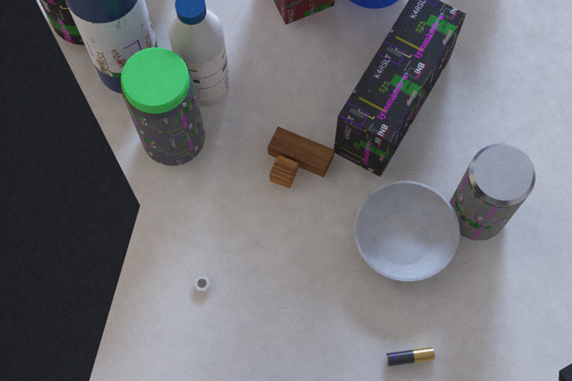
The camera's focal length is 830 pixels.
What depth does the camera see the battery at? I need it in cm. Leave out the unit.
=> 88.1
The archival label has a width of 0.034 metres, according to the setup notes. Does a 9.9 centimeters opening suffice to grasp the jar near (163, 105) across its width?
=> yes
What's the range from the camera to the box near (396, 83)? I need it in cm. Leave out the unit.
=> 87.2
